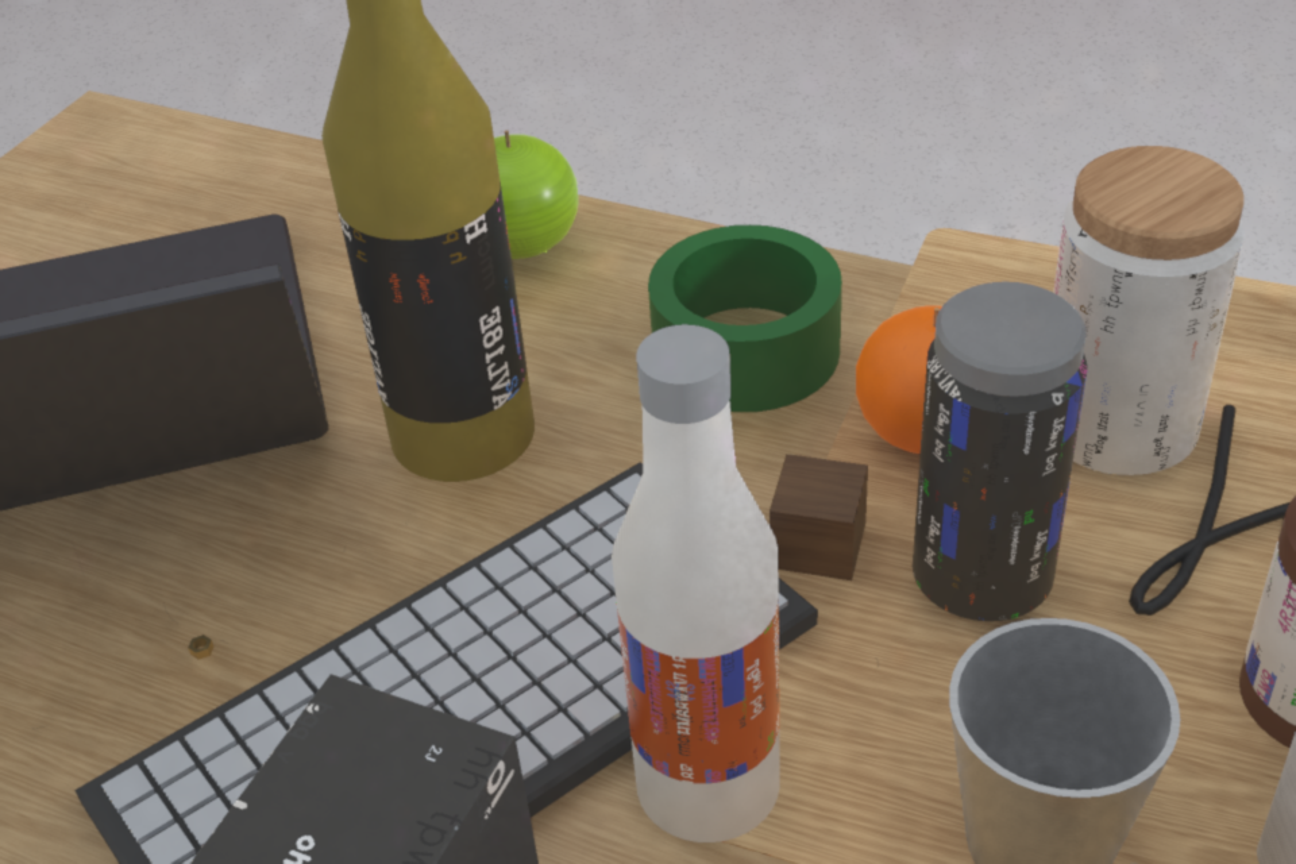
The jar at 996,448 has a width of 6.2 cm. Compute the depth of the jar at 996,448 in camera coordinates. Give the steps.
Real span = 6.2 cm (given)
Endpoints: (920, 446), (1072, 456)
Span in the image = √((1072 − 920)² + (456 − 446)²) = 152 px
Focal length ≈ 1630 px
Depth = focal length × real span ÷ span in the image = 1630 × 6.2 ÷ 152 = 66.5 cm
